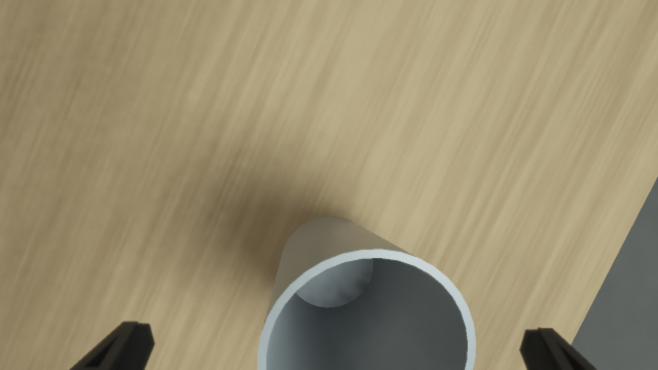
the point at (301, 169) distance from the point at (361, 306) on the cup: 8 cm
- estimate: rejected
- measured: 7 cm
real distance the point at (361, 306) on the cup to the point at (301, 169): 7 cm
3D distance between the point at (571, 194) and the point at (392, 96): 11 cm
